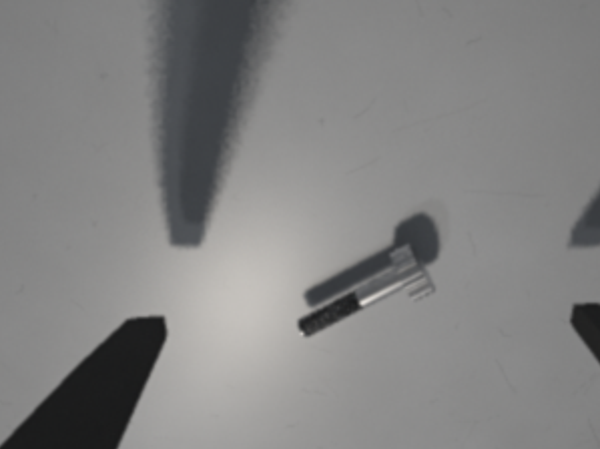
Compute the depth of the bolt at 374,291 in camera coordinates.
130 millimeters
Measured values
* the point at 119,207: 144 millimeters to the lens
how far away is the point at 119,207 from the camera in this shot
144 millimeters
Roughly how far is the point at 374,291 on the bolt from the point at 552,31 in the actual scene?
82 millimeters
